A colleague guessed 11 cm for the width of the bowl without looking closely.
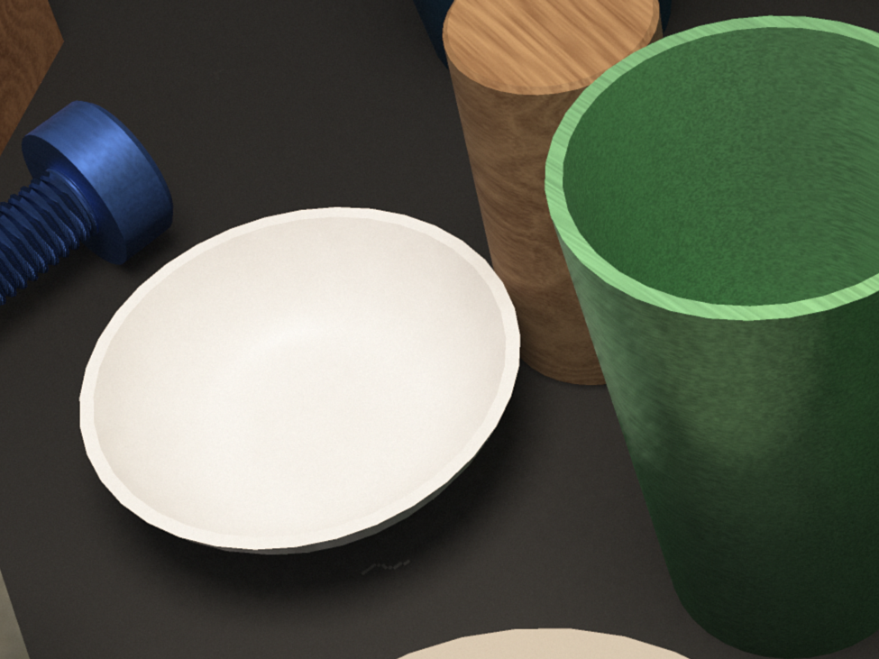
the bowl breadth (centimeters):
9.6
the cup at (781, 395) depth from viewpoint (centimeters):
35.3
